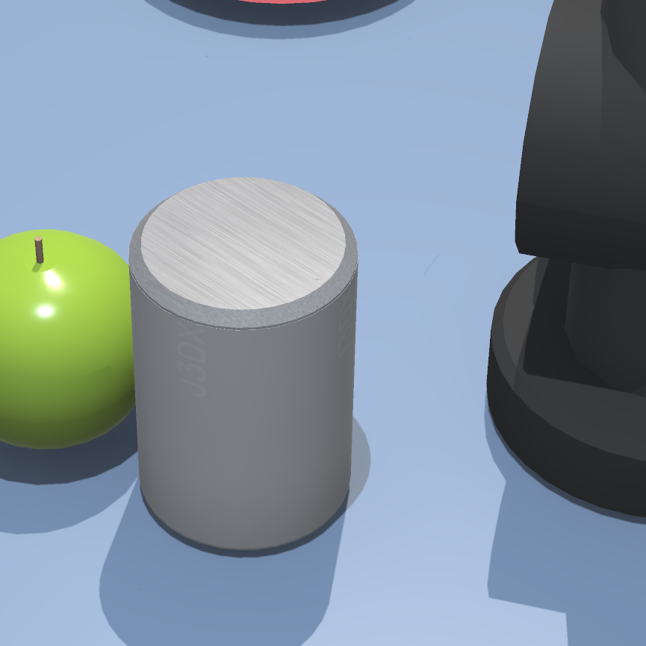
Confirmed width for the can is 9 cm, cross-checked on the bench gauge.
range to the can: 96.5 cm
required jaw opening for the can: 9 cm
